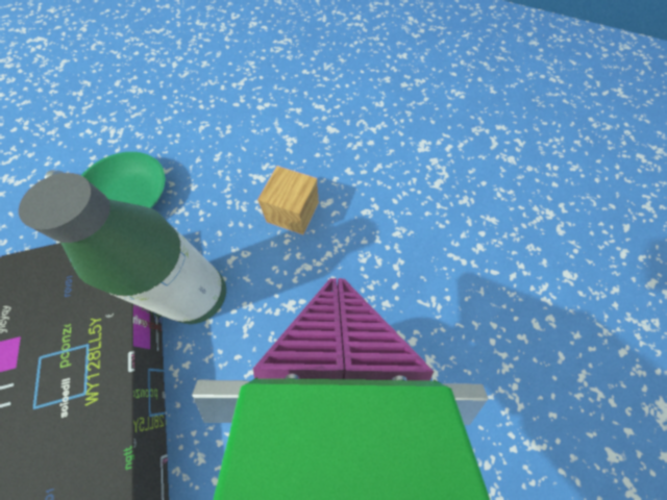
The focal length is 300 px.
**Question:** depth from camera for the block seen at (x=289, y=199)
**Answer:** 26.6 centimetres

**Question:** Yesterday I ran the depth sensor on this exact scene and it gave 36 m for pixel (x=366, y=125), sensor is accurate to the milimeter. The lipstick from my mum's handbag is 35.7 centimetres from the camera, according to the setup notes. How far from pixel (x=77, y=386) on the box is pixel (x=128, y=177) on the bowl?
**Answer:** 21.2 centimetres

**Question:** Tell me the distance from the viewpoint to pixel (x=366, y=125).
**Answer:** About 35.7 centimetres, going by the photo. Is 36 m a typo?

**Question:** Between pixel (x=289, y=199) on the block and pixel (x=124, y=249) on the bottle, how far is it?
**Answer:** 13.8 centimetres

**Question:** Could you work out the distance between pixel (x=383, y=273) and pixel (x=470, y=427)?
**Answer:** 13.8 centimetres

